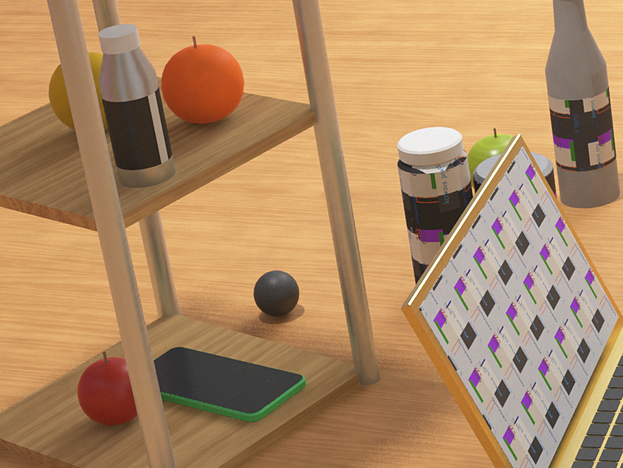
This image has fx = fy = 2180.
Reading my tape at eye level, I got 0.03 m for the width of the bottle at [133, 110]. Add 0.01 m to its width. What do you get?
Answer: 0.04 m
